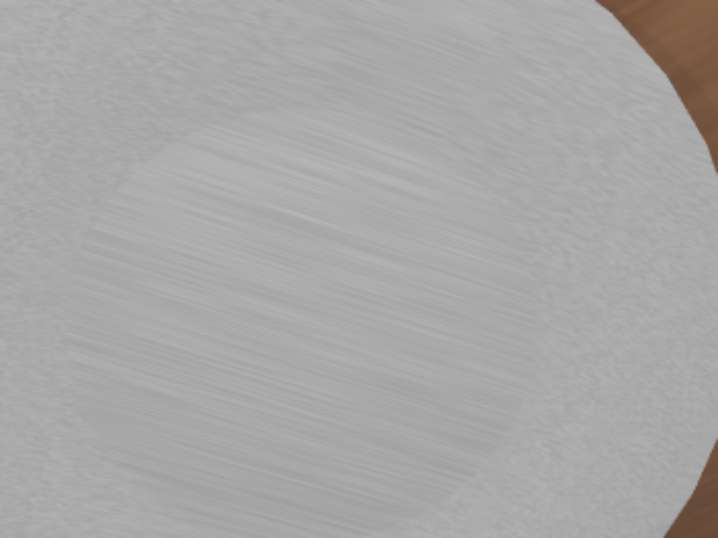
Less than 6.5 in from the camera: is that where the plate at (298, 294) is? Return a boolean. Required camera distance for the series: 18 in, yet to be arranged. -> False.
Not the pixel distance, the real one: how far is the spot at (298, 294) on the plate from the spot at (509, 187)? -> Approximately 2.9 in.
